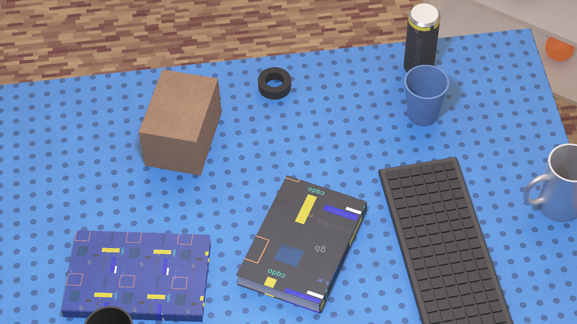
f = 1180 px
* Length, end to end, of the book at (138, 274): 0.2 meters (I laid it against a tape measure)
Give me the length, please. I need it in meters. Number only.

0.2

